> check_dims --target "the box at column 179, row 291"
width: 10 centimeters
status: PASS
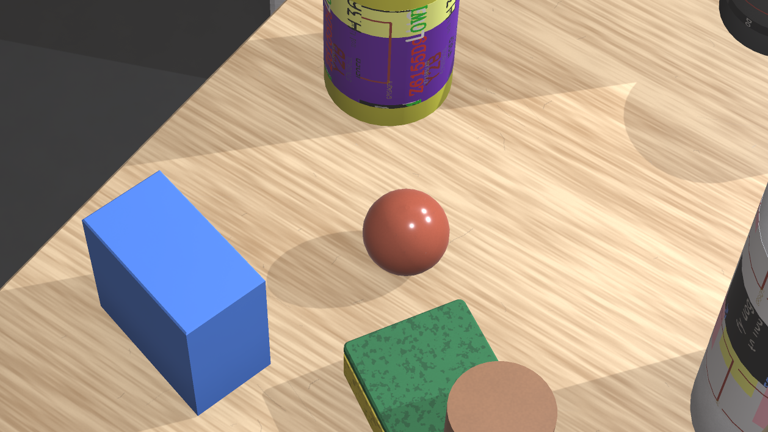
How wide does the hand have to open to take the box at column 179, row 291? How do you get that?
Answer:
True size = 10.0 cm (given)
There's nothing to calculate: the width is 10.0 cm.
